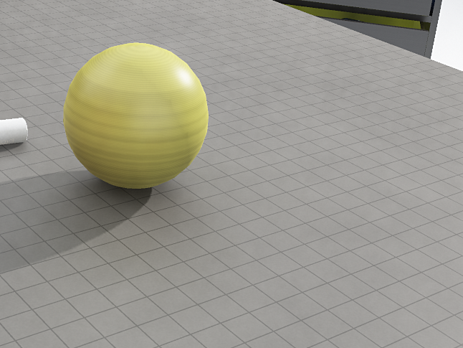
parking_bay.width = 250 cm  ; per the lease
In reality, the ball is 5.5 cm wide.
